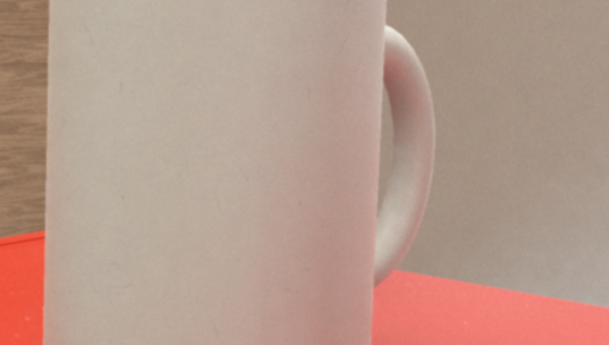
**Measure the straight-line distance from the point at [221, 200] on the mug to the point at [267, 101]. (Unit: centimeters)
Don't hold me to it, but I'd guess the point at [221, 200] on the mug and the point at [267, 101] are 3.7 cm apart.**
2.1 cm

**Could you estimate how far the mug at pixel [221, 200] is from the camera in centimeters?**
35.3 cm

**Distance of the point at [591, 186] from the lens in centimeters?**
350.7 cm

